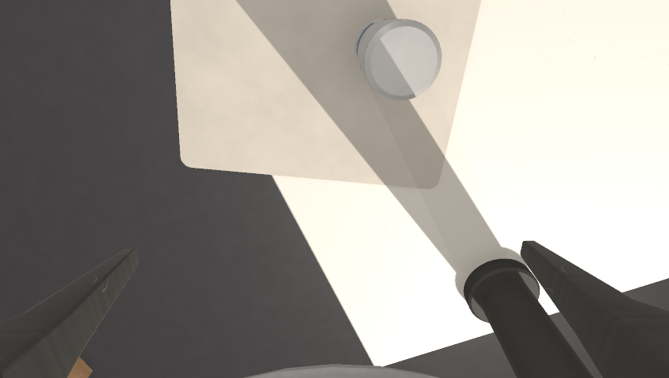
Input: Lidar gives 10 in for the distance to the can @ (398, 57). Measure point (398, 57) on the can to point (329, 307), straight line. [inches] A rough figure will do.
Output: 53 in.
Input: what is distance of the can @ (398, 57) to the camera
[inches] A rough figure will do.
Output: 10 in.
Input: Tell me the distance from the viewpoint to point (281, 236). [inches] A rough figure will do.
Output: 53 in.
